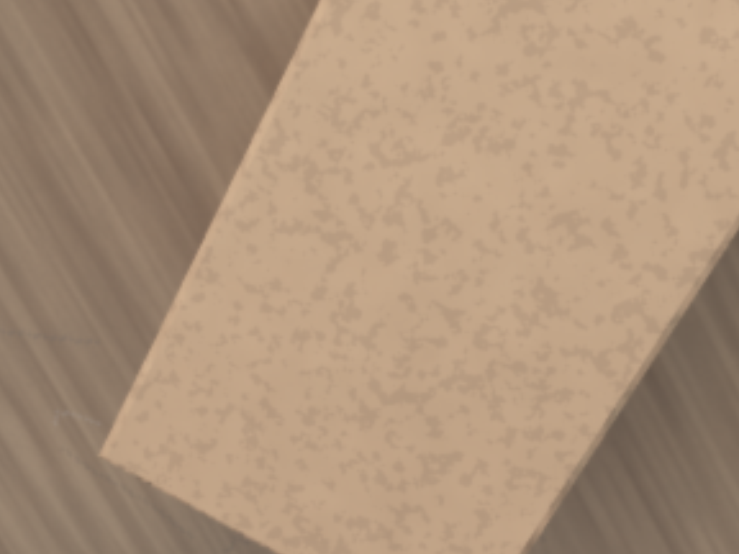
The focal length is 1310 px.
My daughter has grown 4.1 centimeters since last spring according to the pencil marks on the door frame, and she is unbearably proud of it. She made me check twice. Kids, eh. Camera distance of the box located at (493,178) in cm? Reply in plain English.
Along the camera's viewing axis, the box located at (493,178) is 10.7 centimeters out.
